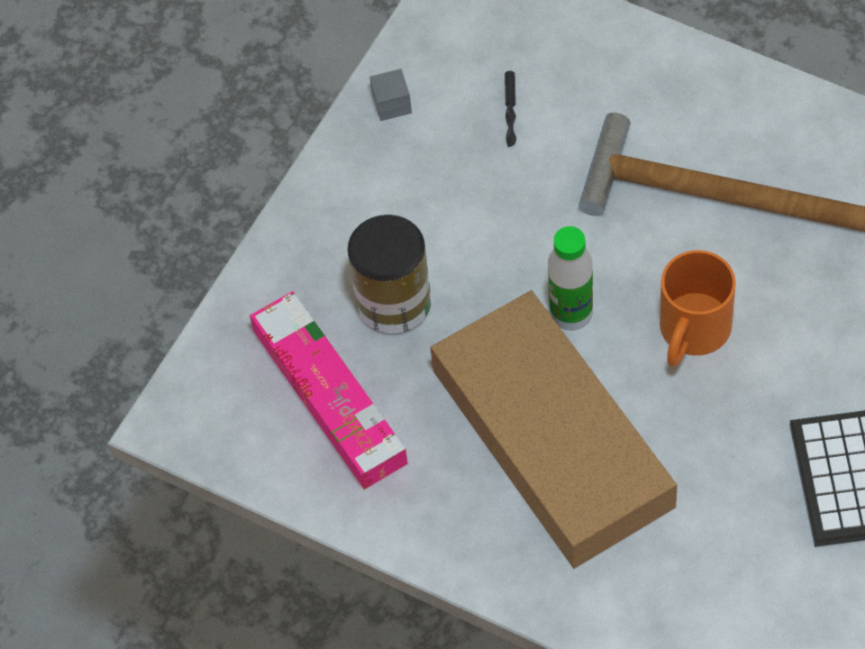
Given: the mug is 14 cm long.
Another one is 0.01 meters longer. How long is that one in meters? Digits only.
0.15
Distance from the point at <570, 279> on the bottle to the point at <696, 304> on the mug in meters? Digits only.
0.21
